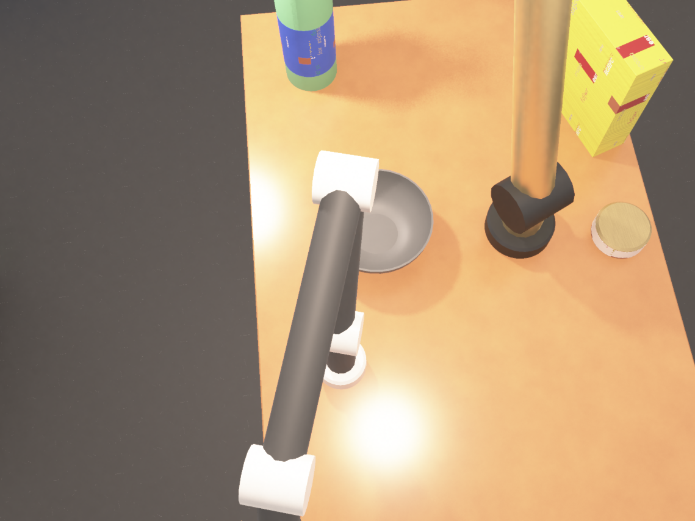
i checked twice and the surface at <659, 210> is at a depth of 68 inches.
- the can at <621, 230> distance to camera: 34.7 inches
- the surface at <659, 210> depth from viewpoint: 68 inches
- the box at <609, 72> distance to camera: 33 inches
